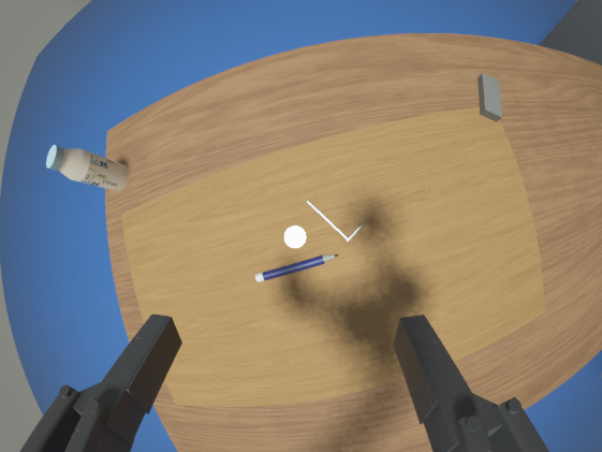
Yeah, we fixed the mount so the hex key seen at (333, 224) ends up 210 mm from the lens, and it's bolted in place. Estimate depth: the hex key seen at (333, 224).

From what you told me, 210 mm.

